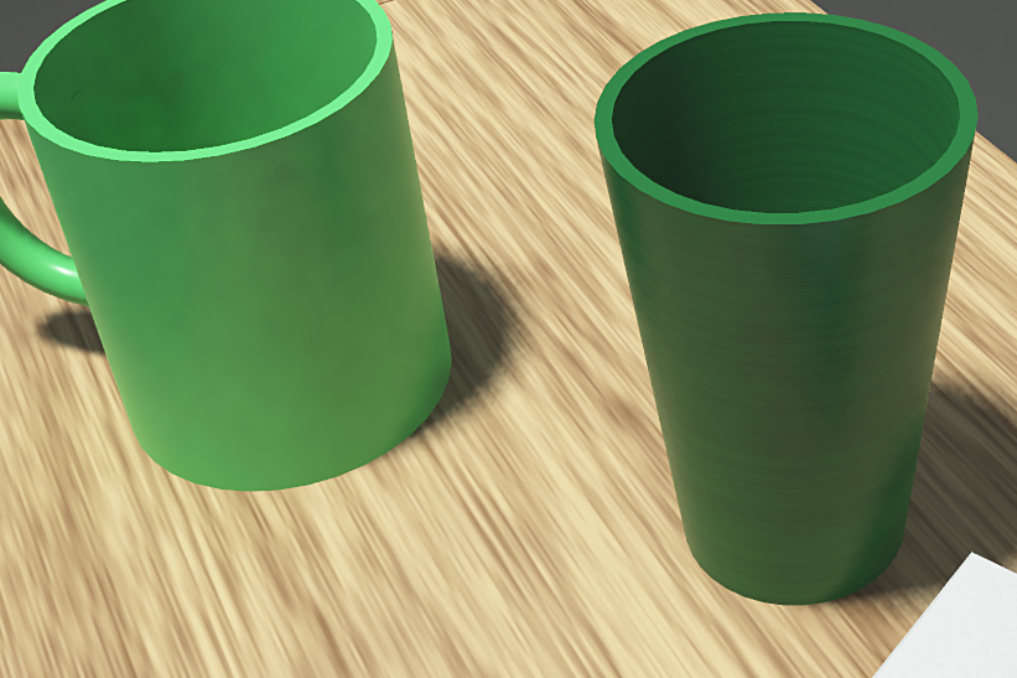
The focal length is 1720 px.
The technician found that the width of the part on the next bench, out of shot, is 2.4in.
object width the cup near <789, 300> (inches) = 2
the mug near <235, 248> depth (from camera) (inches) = 13
